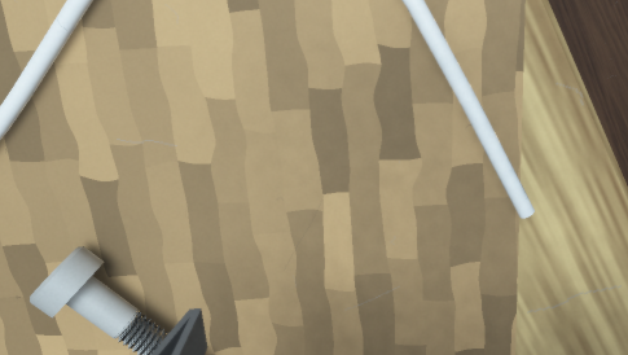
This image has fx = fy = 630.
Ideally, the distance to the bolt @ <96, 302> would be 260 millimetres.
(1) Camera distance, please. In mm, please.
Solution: 214
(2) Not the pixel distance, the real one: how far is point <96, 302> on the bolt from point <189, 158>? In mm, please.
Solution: 55
